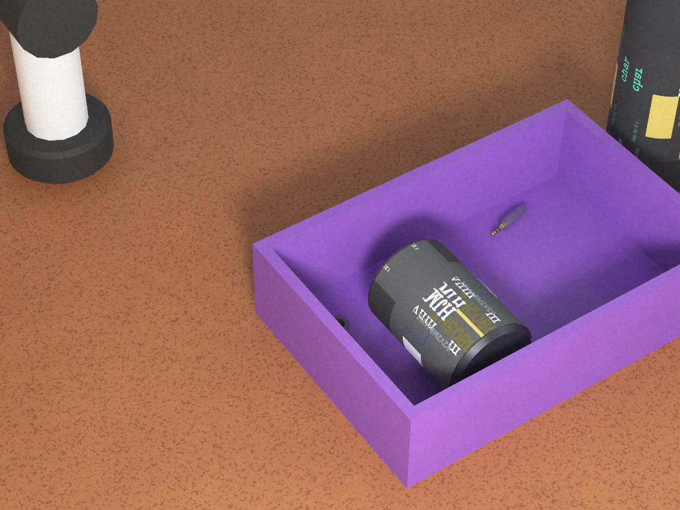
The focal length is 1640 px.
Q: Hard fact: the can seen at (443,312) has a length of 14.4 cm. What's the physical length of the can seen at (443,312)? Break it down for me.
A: True size = 14.4 cm (given)
No estimate is needed, so the answer is 14.4 cm.
